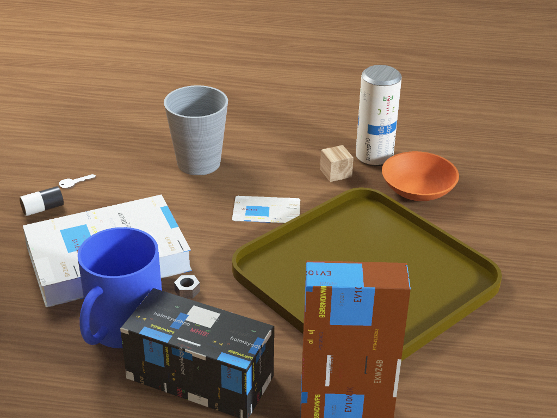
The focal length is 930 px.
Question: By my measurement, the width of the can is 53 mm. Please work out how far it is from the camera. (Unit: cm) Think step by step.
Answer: Physical span = 5.3 cm (as stated)
Edge pixels: (358, 113), (397, 116)
Span in the image = √((397 − 358)² + (116 − 113)²) = 39 px
Depth = focal length × physical span / span in the image = 930 × 5.3 / 39 = 126.4 cm
